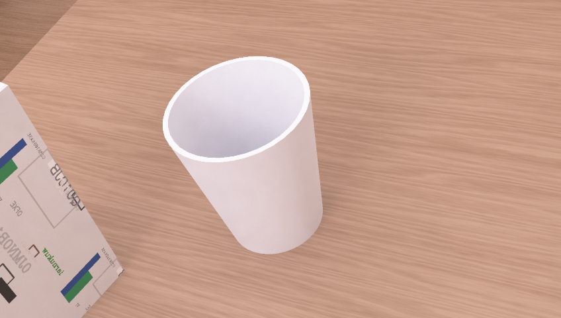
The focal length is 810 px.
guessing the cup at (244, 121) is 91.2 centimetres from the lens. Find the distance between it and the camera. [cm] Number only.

48.5

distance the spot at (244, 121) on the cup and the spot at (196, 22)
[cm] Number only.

20.9

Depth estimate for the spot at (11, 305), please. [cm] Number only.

43.5

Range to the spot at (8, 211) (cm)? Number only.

41.4

